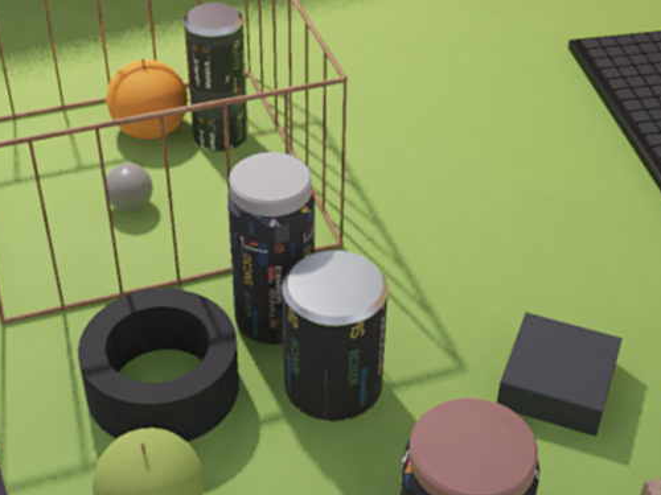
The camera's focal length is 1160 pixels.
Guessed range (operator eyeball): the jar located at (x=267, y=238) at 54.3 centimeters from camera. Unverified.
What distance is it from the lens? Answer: Estimated at 83.3 centimeters.
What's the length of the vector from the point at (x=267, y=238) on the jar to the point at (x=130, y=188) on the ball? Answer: roughly 21.7 centimeters
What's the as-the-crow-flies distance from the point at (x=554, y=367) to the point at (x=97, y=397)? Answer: I get 33.3 centimeters.
